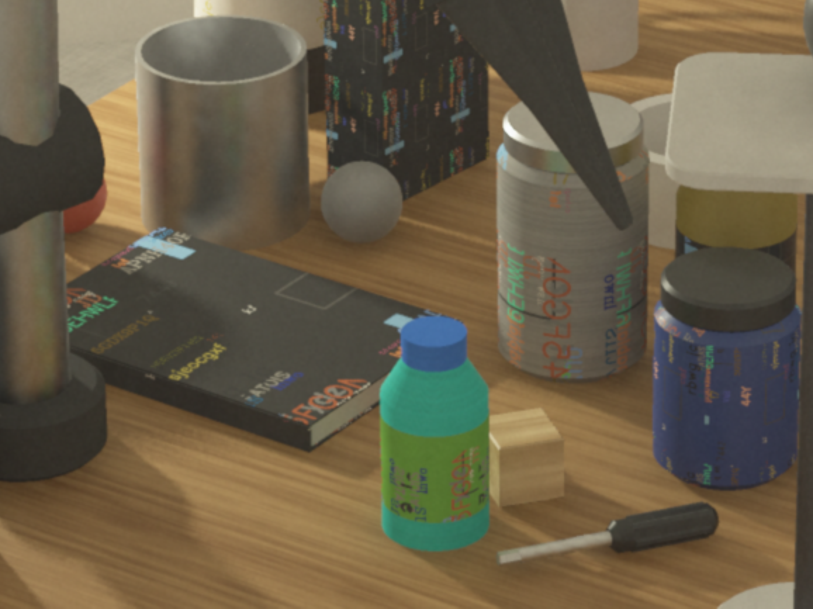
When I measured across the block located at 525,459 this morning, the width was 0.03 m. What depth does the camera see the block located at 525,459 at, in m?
1.74 m.
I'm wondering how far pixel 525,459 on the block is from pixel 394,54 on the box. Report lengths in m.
0.28 m
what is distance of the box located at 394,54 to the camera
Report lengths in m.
The camera is 1.97 m from the box located at 394,54.
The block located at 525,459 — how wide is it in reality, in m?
0.03 m, going by the figure you gave.
